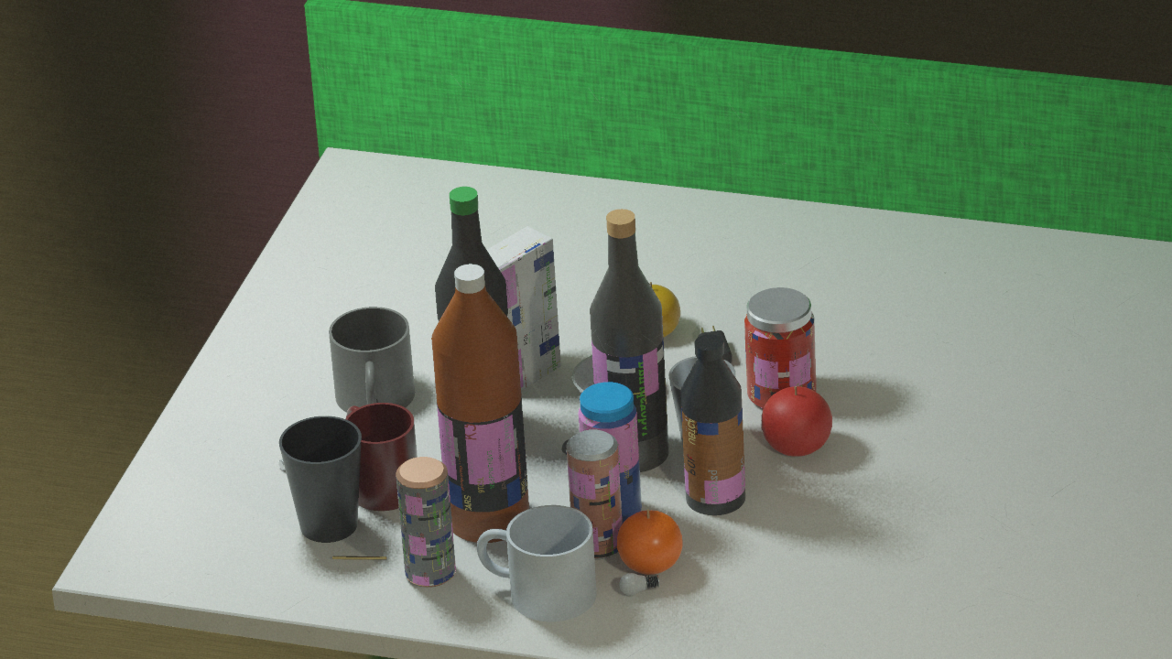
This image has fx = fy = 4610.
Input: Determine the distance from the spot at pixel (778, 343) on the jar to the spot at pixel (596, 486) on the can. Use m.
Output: 0.32 m
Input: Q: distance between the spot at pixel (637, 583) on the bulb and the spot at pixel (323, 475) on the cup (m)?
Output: 0.35 m
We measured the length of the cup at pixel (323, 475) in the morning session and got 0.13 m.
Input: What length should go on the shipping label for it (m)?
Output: 0.13 m
